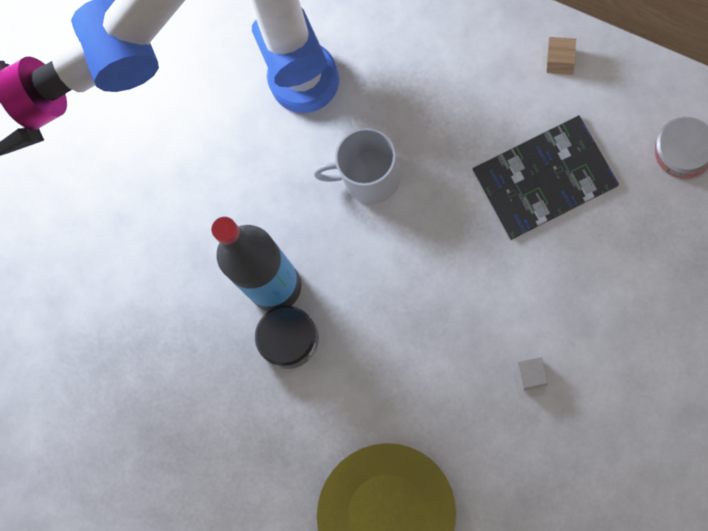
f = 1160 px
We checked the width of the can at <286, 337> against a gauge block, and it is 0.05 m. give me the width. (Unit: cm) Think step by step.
Actual span = 5.0 cm (given)
No estimate is needed, so the answer is 5.0 cm.
